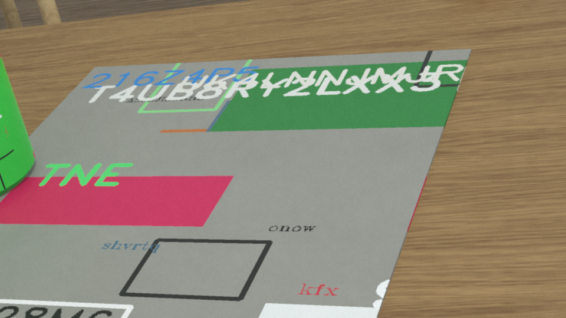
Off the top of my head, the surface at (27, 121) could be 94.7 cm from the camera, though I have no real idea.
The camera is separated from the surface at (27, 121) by 78.3 cm.
